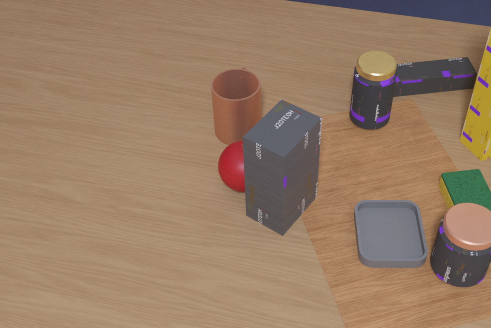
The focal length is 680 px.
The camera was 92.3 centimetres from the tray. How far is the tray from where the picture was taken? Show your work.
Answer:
Depth ≈ 92.3 cm, as given
There's nothing to calculate: the depth is 92.3 cm.
